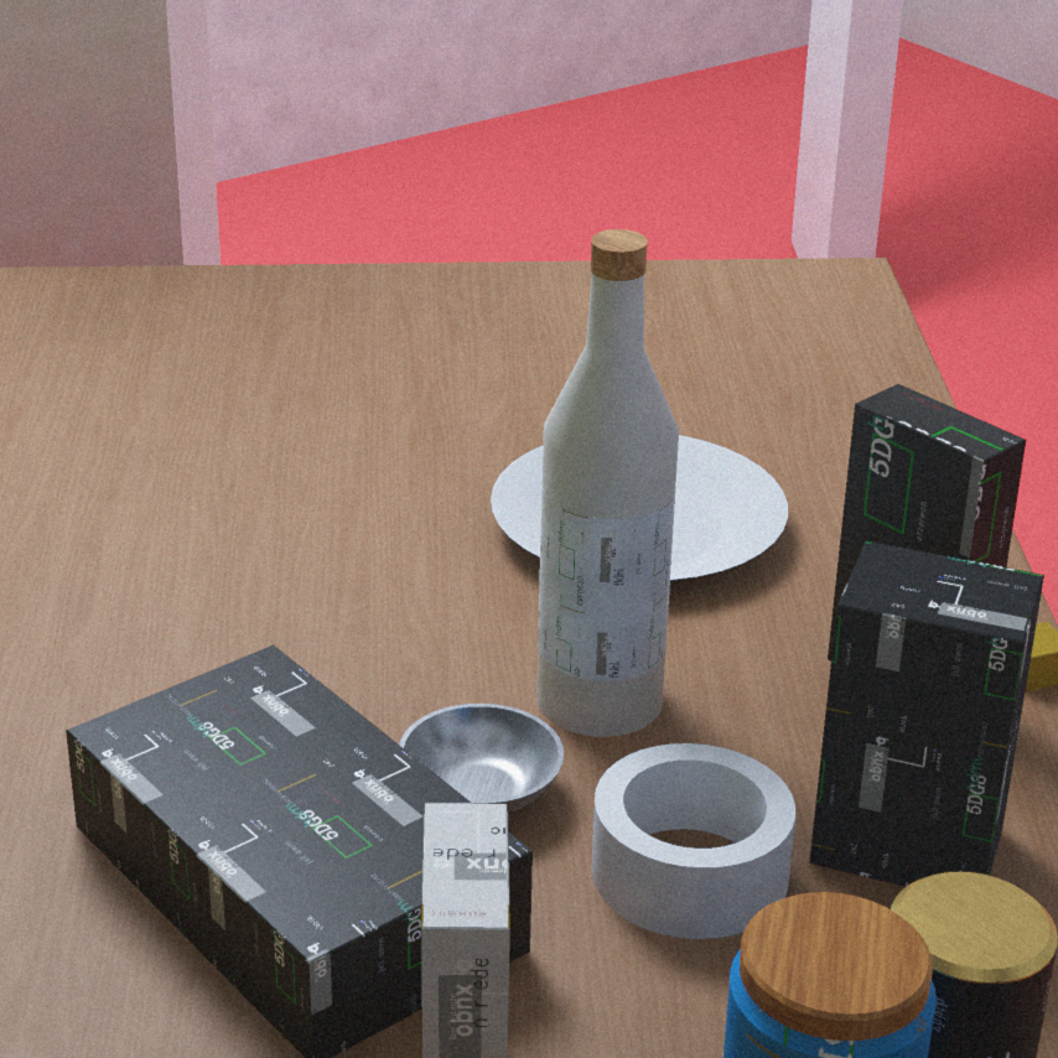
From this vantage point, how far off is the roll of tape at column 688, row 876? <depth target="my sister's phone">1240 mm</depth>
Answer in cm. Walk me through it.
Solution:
Physical size ≈ 10.2 cm
Opposite edges: (593, 834), (790, 847)
Size in pixels = √((790 - 593)² + (847 - 834)²) = 197 px
Focal length ≈ 2190 px
Distance from the camera = focal length · physical size / size in pixels = 2190 · 10.2 / 197 = 113.4 cm
